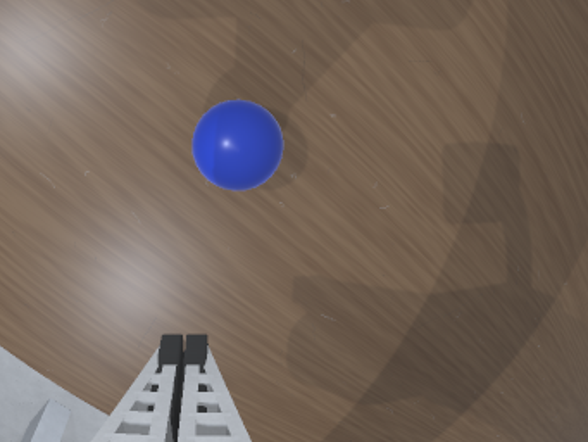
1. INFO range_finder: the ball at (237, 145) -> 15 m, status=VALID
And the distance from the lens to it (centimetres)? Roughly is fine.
About 15 centimetres, going by the photo. Is 15 m a typo?
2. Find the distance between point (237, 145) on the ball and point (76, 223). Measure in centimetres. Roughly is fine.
Approx. 10 centimetres.
